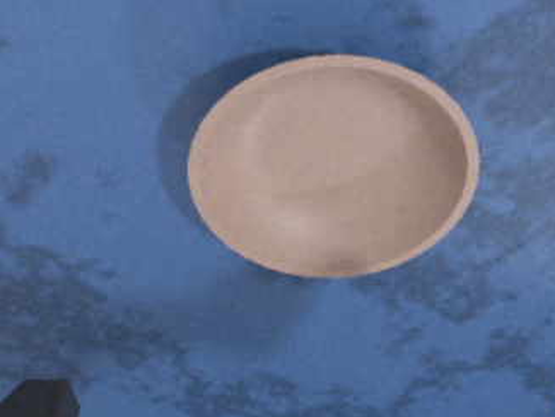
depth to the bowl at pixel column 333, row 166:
19cm
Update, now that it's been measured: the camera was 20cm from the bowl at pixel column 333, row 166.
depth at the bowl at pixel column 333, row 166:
20cm
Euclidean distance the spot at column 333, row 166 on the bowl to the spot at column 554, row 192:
7cm
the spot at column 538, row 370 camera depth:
28cm
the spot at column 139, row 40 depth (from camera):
18cm
